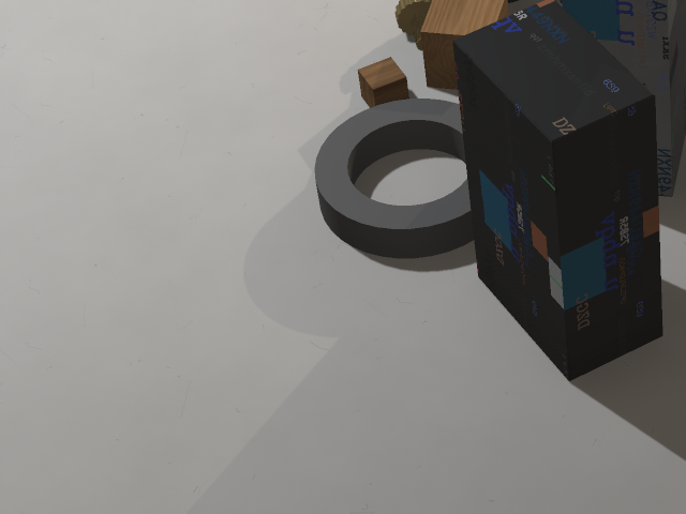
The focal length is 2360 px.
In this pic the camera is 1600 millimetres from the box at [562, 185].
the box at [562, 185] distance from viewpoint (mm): 1600
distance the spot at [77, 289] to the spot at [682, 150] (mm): 497
